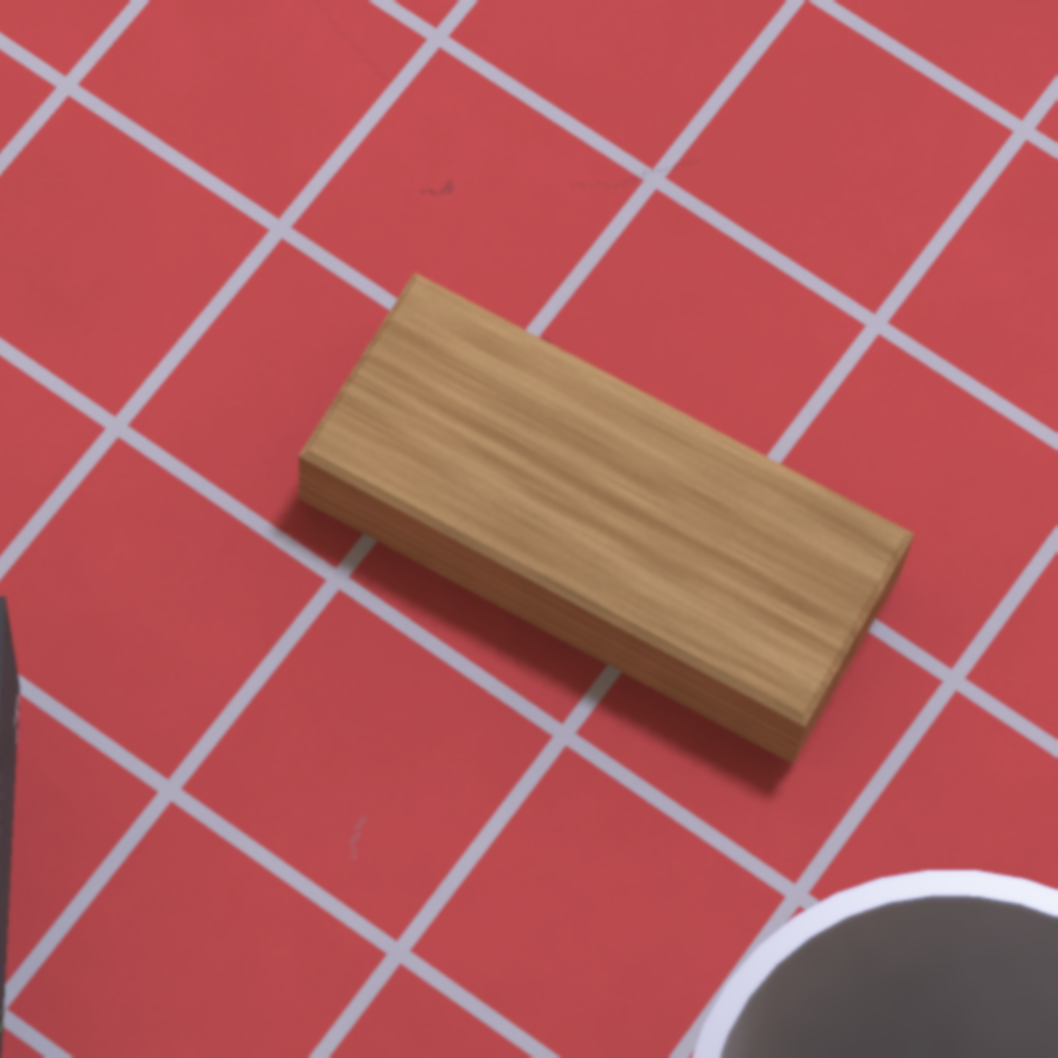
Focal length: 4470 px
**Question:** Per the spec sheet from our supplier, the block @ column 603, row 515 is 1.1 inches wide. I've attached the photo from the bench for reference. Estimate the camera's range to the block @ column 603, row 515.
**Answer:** Measured from the camera, the block @ column 603, row 515 is 18.9 inches away.

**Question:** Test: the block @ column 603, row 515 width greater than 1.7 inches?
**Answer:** no

